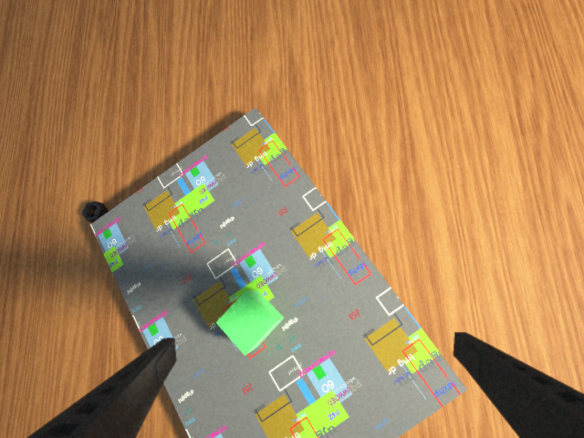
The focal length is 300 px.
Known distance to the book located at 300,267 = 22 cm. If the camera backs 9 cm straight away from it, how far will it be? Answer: Going by the figure you gave, it's 31 cm.
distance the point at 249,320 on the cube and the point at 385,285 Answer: I get 9.5 cm.
